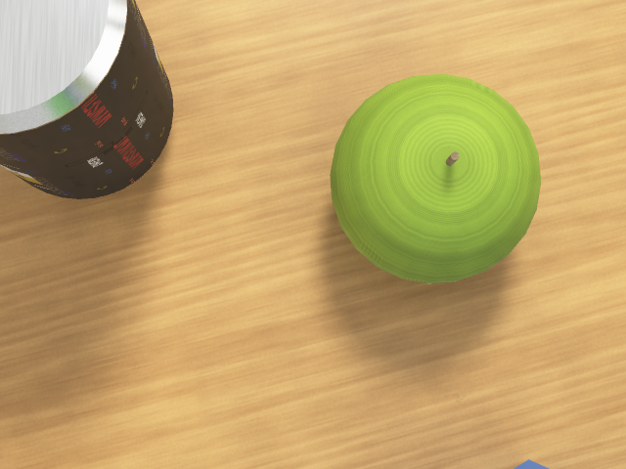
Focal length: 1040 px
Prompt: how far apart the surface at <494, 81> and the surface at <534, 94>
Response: 16 mm.

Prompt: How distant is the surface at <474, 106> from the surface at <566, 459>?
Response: 136 mm.

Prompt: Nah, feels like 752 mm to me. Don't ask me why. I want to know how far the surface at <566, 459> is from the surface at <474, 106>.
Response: 136 mm.

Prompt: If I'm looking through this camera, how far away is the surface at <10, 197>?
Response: 378 mm.

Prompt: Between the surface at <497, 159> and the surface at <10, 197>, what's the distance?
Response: 176 mm.

